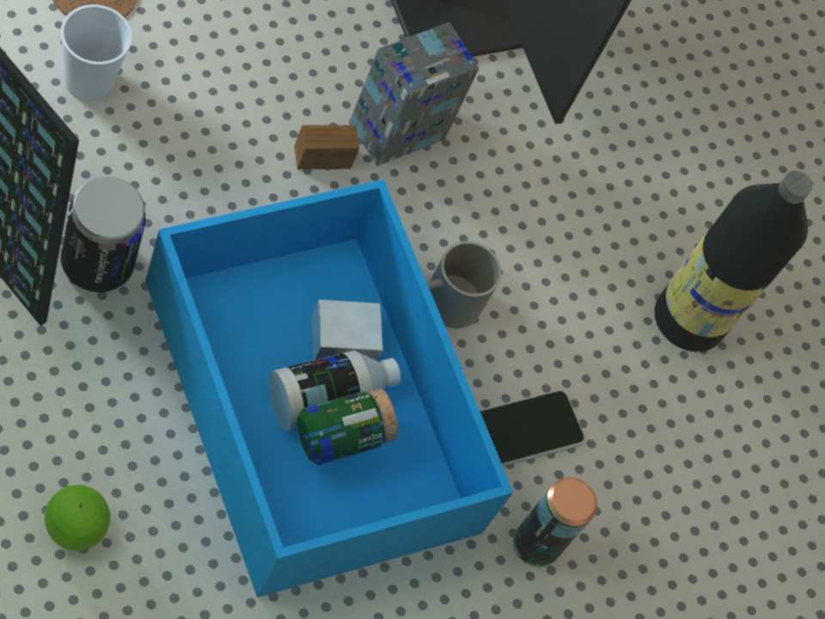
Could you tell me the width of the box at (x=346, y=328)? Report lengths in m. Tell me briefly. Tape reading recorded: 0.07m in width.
0.07m, as you mentioned.
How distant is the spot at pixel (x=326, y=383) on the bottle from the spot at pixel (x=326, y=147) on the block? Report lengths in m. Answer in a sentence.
It comes to 0.28m.
